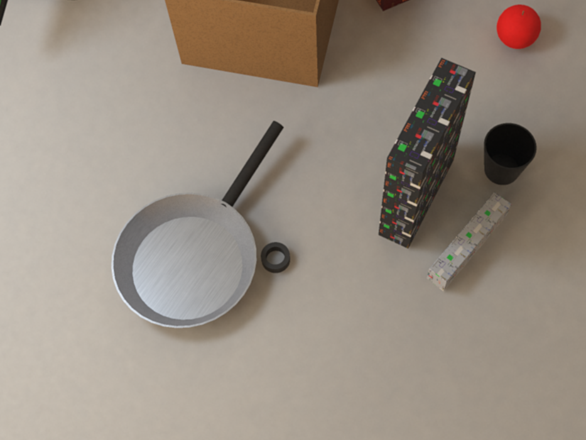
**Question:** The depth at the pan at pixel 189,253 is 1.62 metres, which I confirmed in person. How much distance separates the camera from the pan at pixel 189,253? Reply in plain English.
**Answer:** The pan at pixel 189,253 has a depth from the camera of 1.62 metres.

